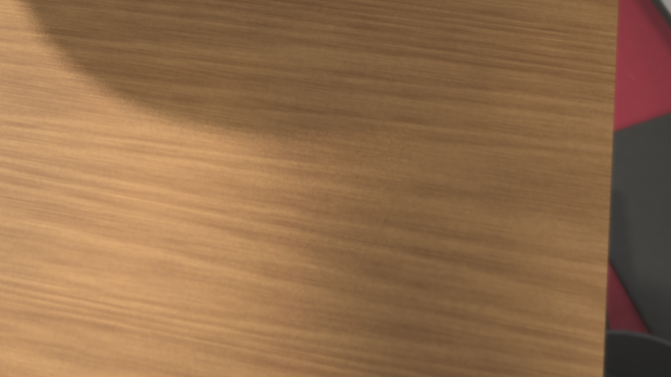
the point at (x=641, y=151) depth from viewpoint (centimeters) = 65.4
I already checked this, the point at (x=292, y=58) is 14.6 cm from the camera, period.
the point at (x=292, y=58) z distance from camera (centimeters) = 14.6
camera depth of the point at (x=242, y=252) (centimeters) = 12.7
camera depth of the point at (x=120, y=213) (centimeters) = 13.2
